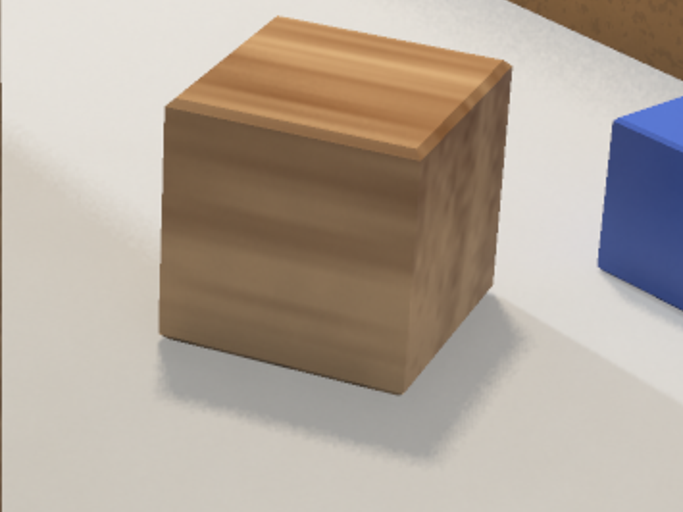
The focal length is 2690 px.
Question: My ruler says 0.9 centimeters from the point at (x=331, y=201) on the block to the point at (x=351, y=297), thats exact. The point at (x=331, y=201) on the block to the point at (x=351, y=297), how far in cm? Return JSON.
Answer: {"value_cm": 0.9}

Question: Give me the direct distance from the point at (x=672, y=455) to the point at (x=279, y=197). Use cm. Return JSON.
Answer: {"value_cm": 4}

